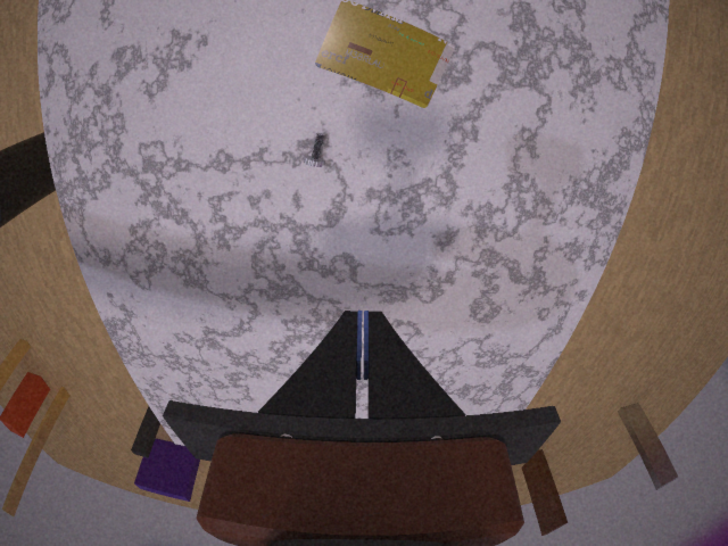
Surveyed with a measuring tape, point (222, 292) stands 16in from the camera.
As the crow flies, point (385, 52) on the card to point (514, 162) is 7in.
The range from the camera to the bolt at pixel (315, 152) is 12in.
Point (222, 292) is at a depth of 16in.
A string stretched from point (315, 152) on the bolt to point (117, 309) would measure 15.5in.
